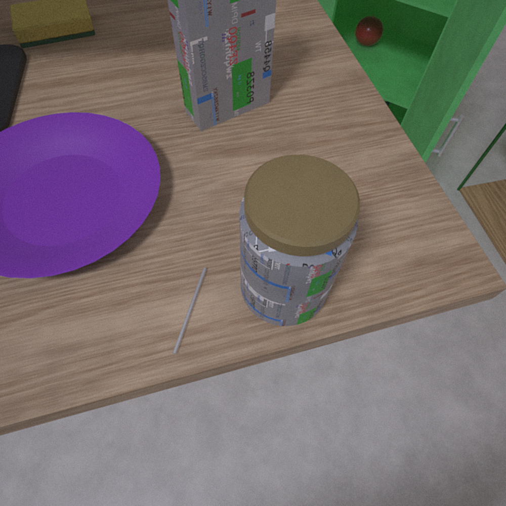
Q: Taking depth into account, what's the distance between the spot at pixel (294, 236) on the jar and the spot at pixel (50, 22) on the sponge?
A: 0.5 m
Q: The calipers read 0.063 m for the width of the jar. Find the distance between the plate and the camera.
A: 0.363 m
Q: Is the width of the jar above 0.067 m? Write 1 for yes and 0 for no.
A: 0
